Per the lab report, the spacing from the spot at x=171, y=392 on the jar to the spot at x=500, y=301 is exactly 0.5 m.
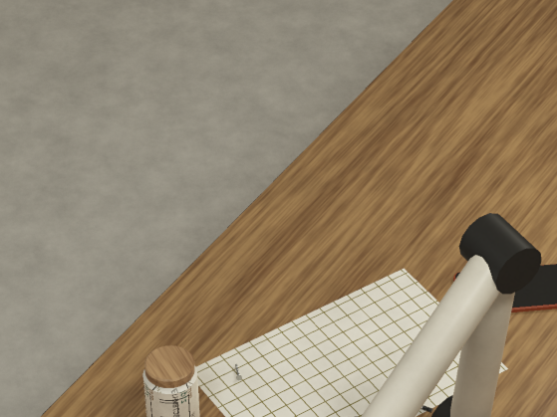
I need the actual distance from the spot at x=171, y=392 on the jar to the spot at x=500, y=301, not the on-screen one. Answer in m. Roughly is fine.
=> 0.5 m
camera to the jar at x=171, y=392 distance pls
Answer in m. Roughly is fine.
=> It's 2.5 m away.
